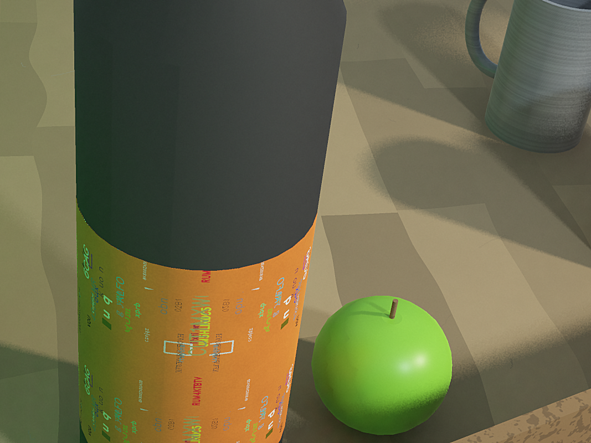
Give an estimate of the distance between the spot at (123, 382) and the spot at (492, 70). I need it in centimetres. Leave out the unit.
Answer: 43.9
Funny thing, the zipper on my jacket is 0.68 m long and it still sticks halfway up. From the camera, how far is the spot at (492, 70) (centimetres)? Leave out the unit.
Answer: 76.7
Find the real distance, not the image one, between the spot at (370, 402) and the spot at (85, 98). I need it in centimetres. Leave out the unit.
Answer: 21
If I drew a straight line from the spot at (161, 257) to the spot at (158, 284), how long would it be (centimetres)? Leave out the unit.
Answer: 1.2
